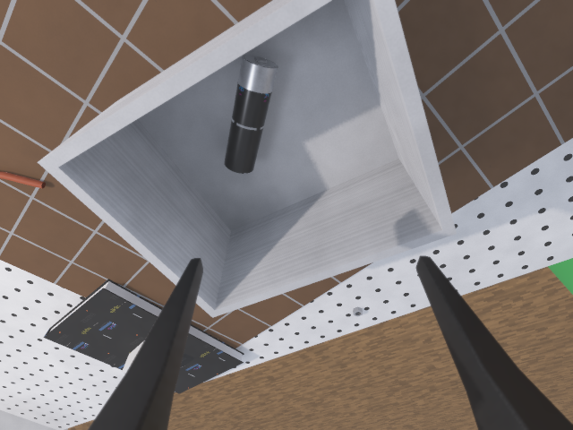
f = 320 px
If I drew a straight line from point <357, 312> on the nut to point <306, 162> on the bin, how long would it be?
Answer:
approximately 199 mm
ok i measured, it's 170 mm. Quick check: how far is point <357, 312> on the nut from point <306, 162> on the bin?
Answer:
170 mm
